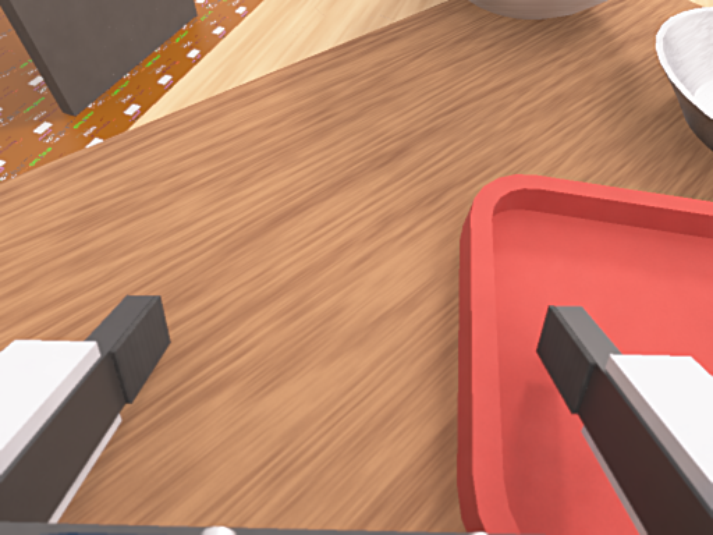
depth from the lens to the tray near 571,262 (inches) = 5.9
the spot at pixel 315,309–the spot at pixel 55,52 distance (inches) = 70.2
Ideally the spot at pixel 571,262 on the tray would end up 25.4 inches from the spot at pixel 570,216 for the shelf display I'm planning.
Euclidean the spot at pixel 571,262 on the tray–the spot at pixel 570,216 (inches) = 0.9
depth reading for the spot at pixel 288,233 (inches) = 6
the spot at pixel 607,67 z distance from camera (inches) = 9.1
